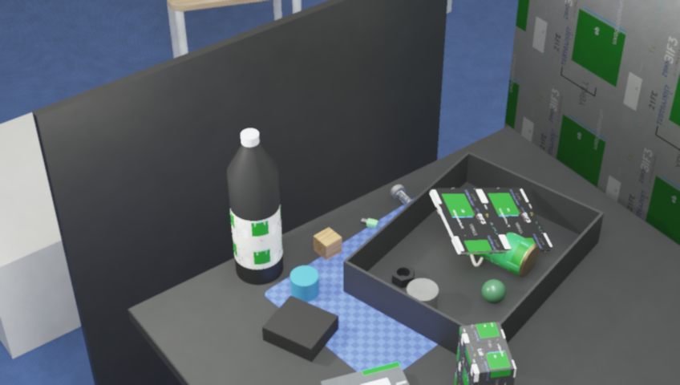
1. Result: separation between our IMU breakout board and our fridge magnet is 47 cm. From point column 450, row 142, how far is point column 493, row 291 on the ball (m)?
1.75 metres
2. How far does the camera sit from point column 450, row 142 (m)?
3.64 metres
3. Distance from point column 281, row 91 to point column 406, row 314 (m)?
0.59 metres
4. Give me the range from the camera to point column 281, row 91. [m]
2.24 metres
